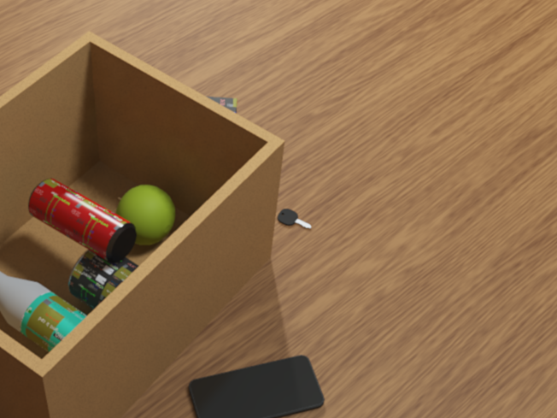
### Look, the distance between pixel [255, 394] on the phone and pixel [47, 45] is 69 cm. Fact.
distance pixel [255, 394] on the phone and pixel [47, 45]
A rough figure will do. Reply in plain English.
It comes to 69 cm.

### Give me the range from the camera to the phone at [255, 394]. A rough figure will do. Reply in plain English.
120 cm from the camera.

